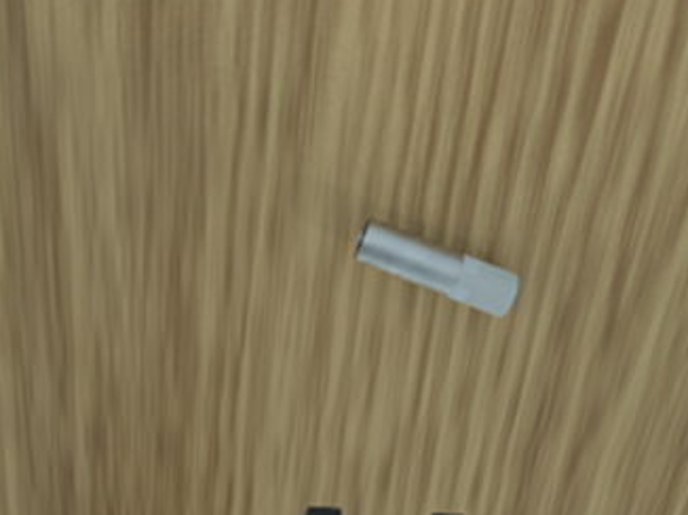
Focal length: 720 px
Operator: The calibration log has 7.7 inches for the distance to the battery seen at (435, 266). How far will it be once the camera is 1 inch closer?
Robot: 6.7 inches
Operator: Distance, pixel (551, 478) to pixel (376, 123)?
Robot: ~5.1 inches
